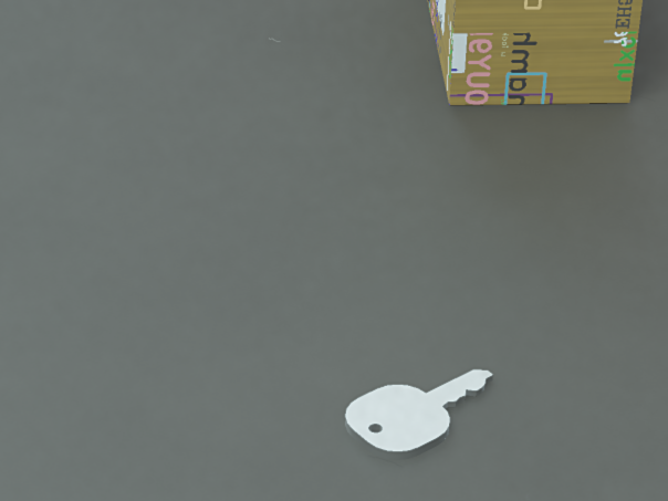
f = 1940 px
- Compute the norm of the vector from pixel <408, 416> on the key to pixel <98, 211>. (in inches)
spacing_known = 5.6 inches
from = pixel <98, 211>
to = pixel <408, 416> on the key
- 5.6 inches
